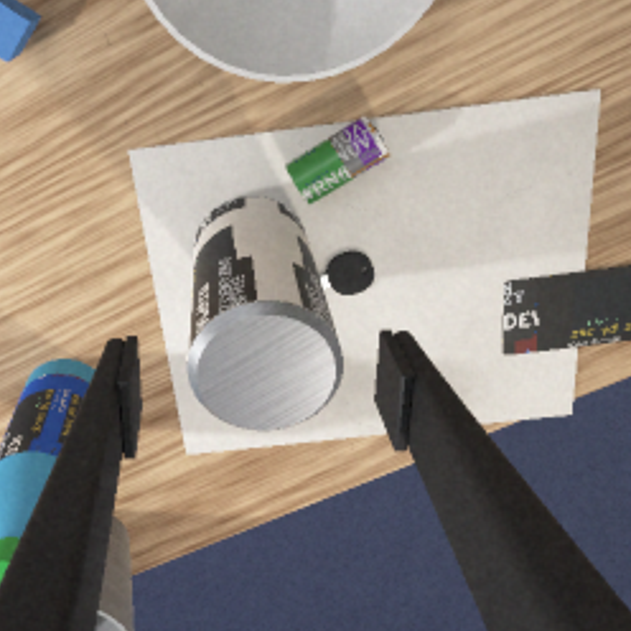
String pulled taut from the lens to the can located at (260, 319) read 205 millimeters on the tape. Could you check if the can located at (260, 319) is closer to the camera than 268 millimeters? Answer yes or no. yes
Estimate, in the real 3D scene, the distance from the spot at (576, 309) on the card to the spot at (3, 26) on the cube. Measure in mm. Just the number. 282
